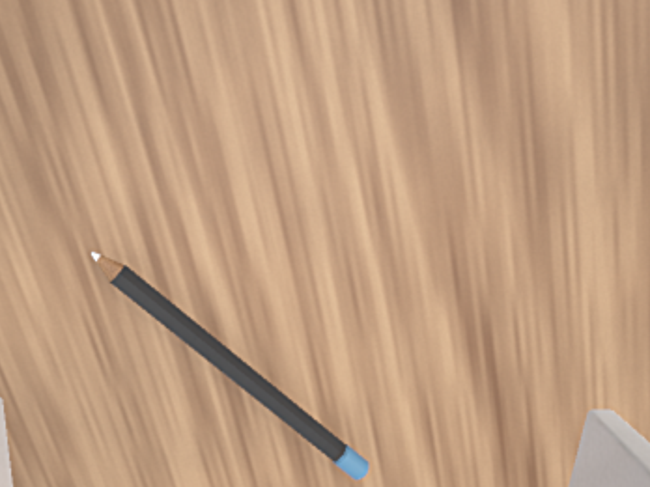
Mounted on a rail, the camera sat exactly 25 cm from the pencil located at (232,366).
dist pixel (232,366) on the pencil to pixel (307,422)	4.2 cm
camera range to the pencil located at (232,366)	25 cm
